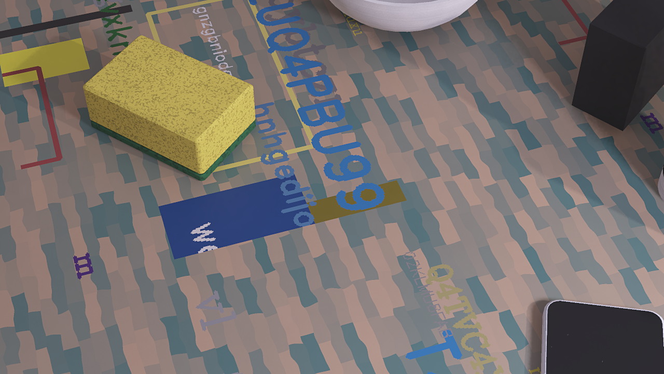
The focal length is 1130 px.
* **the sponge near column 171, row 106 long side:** 10.4cm
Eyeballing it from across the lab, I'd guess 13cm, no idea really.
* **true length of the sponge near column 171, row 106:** 10.4cm
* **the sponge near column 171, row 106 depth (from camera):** 72.7cm
